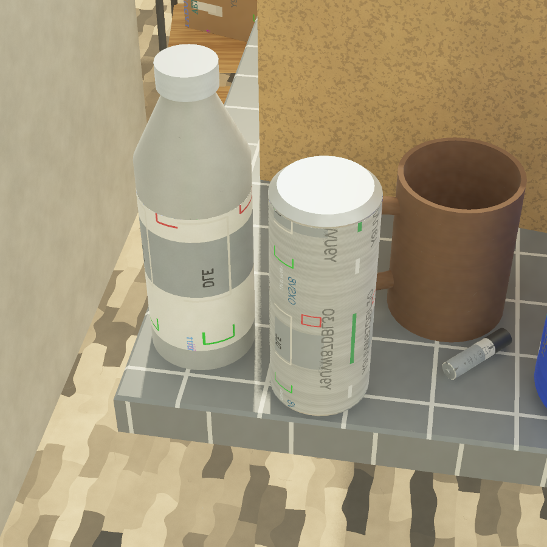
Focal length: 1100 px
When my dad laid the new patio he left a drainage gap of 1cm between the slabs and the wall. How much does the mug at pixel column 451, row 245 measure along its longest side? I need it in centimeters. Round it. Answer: 11cm
